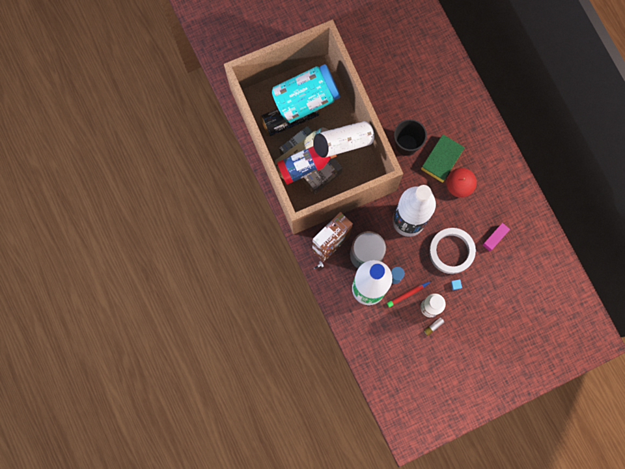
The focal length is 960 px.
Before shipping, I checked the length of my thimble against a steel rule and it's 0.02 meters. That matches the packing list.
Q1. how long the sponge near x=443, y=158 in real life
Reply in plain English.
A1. Estimated 0.1 meters.

